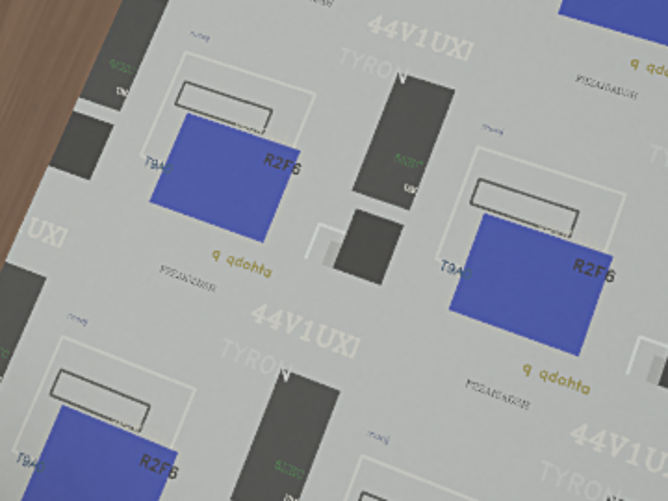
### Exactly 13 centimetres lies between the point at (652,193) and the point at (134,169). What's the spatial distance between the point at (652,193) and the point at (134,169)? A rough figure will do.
13 centimetres.

